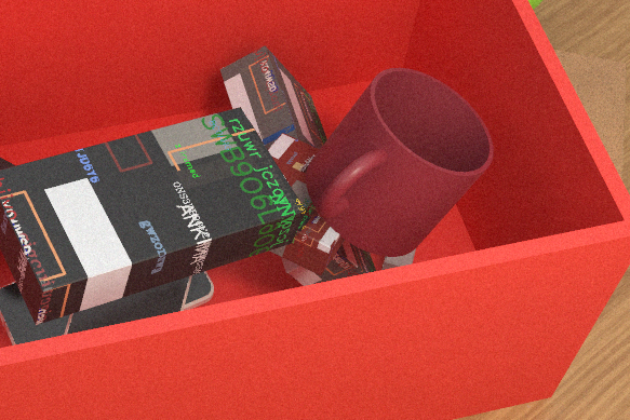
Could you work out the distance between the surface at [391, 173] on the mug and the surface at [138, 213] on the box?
6.1 inches

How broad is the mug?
4.7 inches

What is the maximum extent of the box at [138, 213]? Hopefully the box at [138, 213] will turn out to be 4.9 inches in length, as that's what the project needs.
6.9 inches

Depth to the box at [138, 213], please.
30.4 inches

